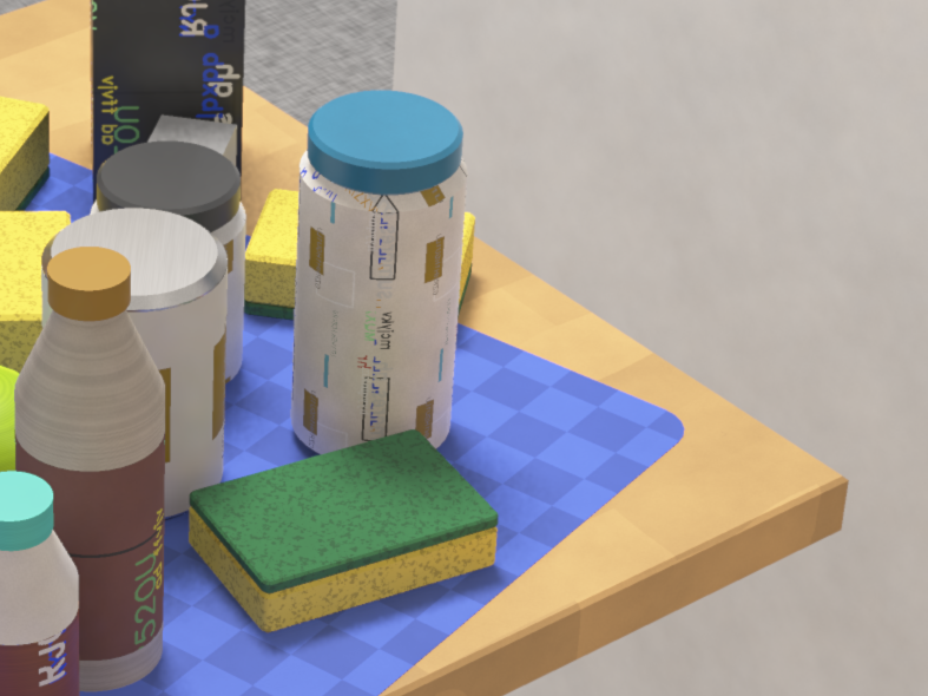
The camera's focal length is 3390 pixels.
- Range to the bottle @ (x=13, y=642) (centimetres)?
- approx. 120 cm
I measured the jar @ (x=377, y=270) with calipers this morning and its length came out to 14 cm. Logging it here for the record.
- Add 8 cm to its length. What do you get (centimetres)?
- 22 cm
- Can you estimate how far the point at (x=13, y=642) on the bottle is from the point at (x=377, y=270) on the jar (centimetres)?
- approx. 24 cm
